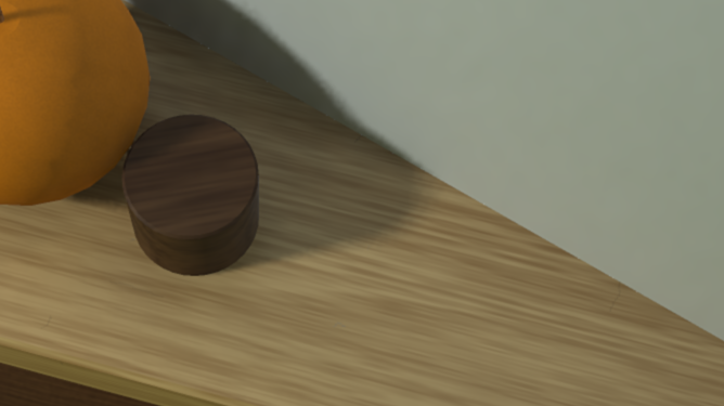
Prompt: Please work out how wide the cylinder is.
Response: About 3.9 centimetres.

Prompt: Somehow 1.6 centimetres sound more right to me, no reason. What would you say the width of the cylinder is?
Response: About 3.9 centimetres.

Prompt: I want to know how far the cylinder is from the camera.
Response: About 37.2 centimetres.

